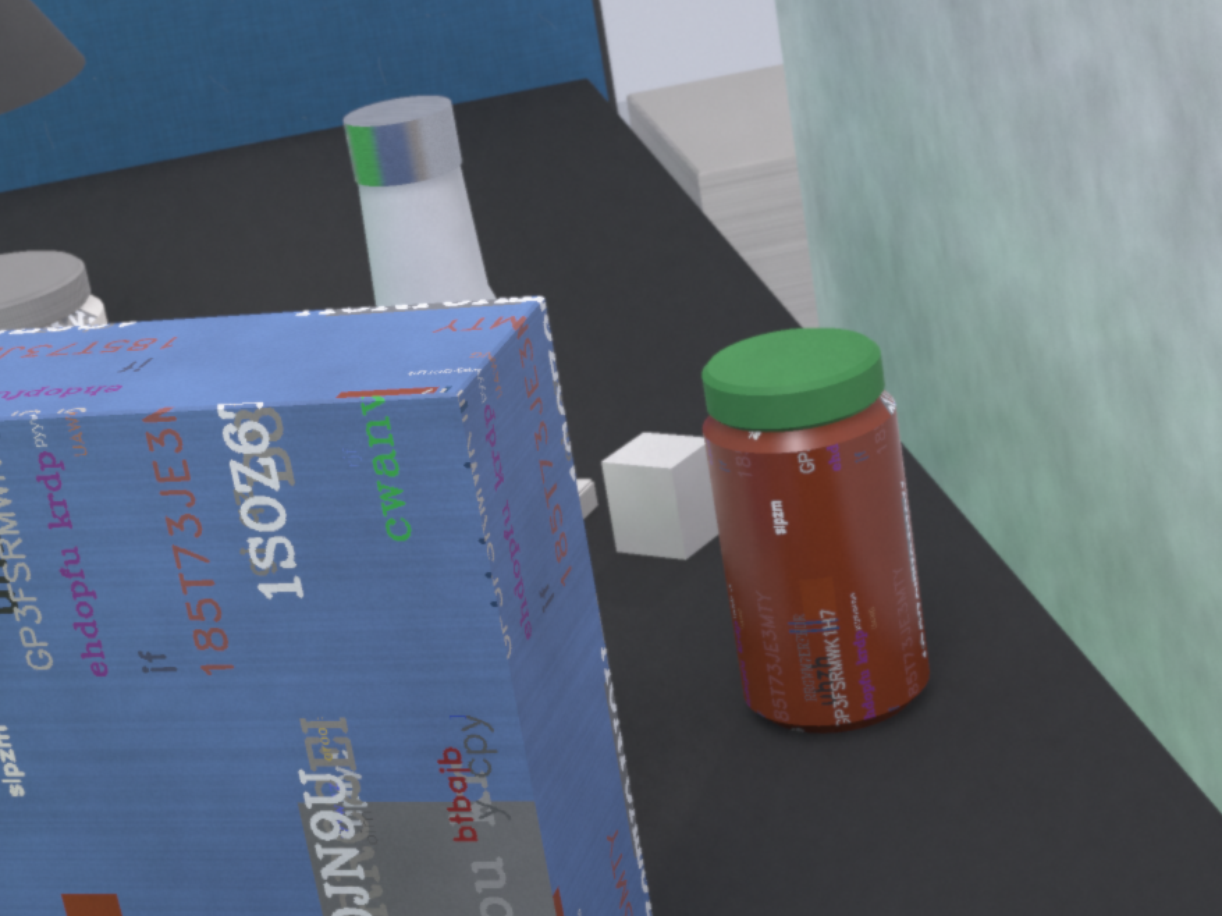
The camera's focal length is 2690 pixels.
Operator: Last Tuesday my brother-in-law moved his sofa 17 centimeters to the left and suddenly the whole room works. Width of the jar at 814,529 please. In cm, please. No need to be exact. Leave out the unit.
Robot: 6
